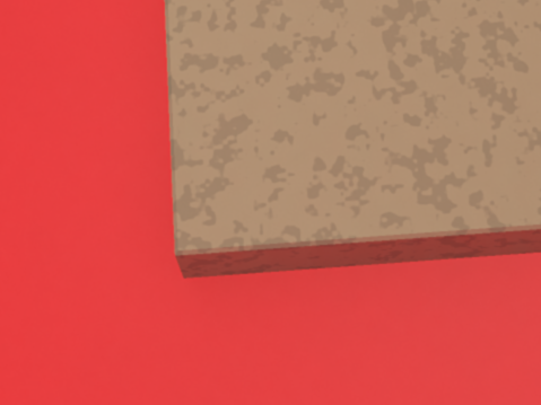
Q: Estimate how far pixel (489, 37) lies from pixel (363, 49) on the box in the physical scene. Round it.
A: 3 cm
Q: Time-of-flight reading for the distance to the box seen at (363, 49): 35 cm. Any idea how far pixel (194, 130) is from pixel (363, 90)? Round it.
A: 4 cm
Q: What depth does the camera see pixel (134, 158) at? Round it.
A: 37 cm
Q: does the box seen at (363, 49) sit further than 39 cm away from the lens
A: no
